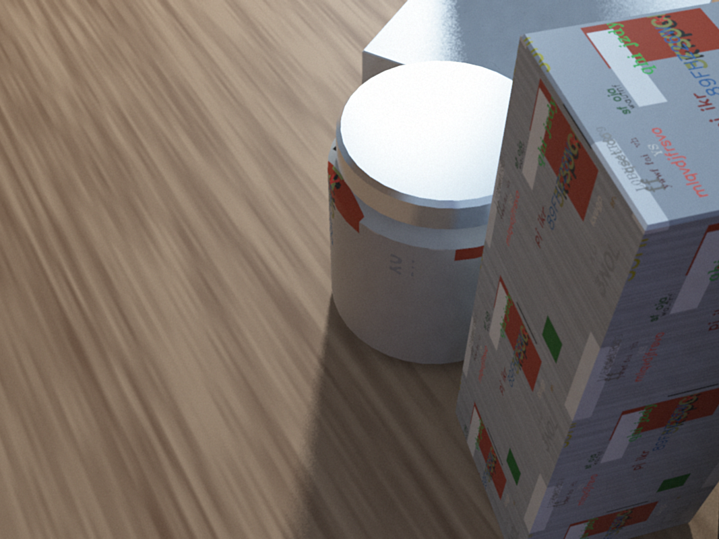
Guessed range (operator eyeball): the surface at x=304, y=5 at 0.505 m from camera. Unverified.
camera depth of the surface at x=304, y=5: 0.556 m.
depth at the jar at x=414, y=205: 0.309 m.
